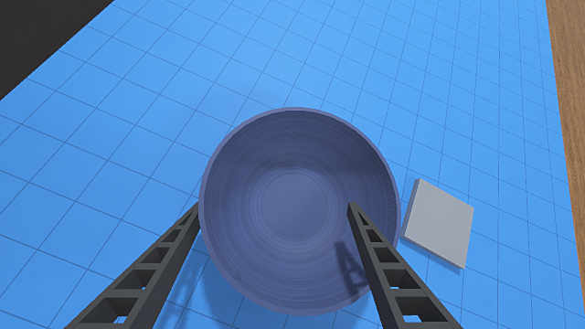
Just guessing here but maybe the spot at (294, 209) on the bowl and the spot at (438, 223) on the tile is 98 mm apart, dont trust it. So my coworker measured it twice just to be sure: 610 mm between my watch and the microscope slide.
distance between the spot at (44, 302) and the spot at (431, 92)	383 mm.
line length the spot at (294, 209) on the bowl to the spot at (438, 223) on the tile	131 mm.
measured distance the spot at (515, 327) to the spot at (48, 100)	430 mm.
